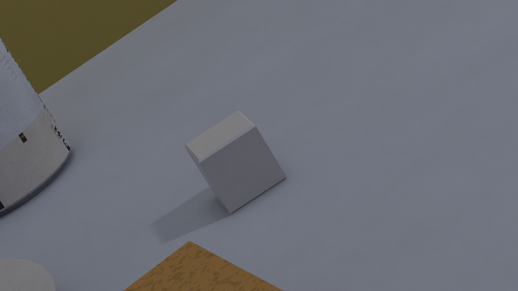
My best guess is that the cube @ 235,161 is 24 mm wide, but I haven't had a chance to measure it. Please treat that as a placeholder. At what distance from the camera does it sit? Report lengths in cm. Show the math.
True size ~ 2.9 cm
Edges: (206, 180), (265, 142)
Size in the image = sqrt((265 - 206)**2 + (180 - 142)**2) = 70 px
Focal length ~ 1520 px
Depth = focal length * true size / size in the image = 1520 * 2.9 / 70 = 63.0 cm
